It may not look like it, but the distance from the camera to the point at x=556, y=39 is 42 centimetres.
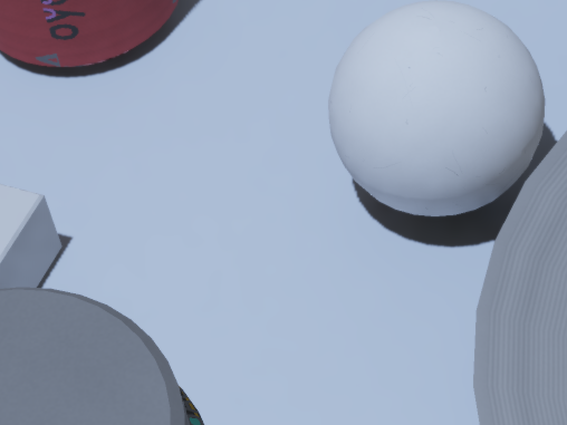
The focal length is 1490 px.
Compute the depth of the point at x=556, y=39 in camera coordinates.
42 centimetres.

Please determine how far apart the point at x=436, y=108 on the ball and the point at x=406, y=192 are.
2.3 centimetres.

